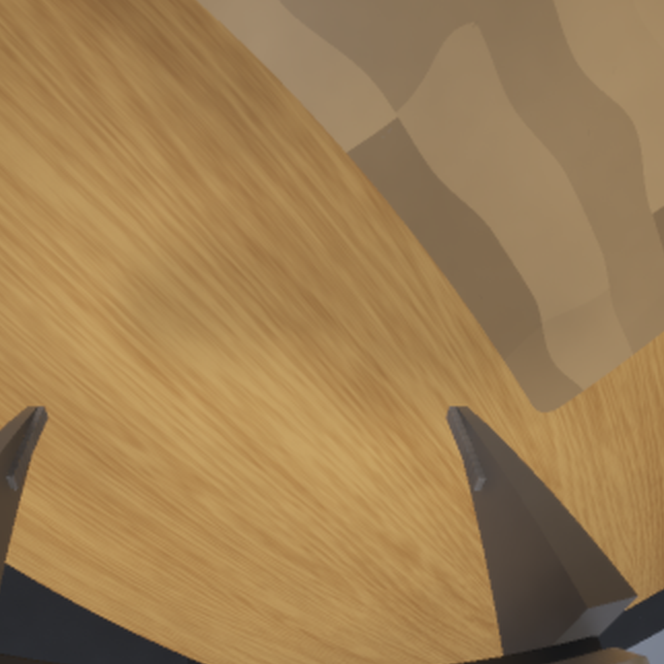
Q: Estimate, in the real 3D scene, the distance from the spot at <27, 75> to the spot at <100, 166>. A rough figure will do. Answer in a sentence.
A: It comes to 4 cm.
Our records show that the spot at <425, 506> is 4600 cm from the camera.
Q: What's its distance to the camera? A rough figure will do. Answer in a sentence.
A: That 4600 cm doesn't fit this picture. I'd estimate 24 cm.
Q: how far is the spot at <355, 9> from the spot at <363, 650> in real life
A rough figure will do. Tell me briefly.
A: About 40 cm.
